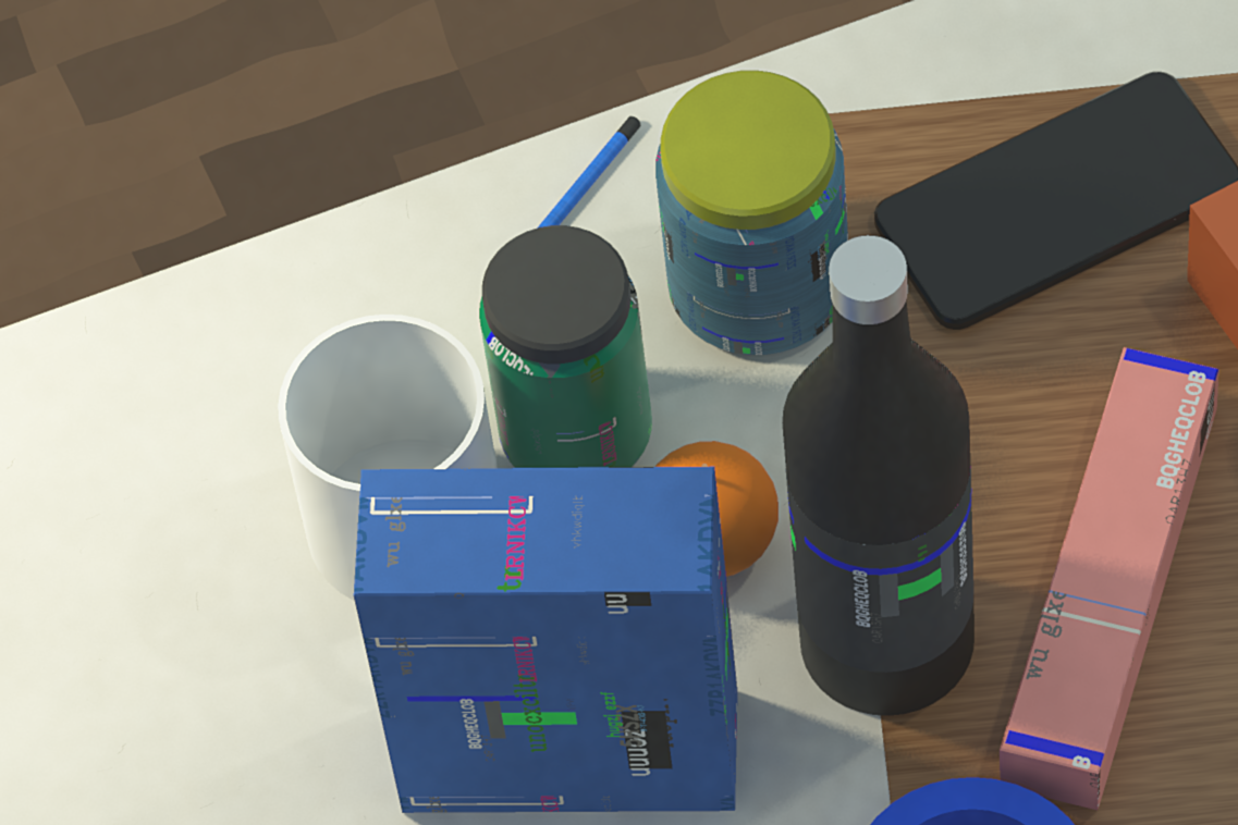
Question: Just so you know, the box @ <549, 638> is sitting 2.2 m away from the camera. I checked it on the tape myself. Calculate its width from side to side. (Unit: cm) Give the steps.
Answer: Depth = 220.0 cm (given)
Opposite edges: (364, 641), (732, 638)
Apparent size = sqrt((732 - 364)**2 + (641 - 638)**2) = 368 px
Focal length ~ 5500 px
True size = depth * apparent size / focal length = 220.0 * 368 / 5500 = 14.7 cm
